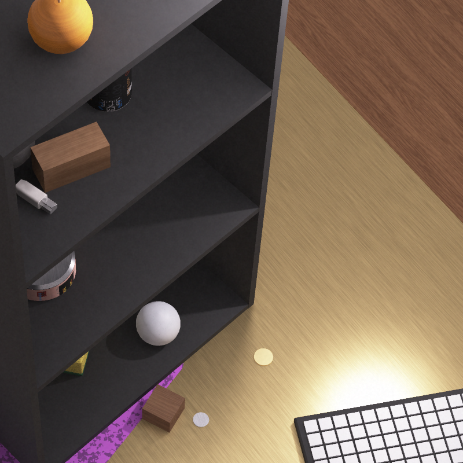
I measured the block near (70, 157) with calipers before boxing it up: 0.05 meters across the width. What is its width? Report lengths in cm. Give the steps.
Physical size = 5.0 cm (from the question)
No estimate is needed, so the answer is 5.0 cm.
